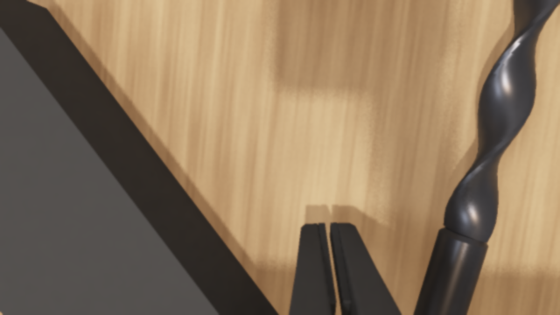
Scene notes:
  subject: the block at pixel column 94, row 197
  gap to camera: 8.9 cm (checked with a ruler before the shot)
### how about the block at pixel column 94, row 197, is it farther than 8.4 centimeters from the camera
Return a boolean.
True

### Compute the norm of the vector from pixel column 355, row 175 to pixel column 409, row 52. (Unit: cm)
Around 3.3 centimeters

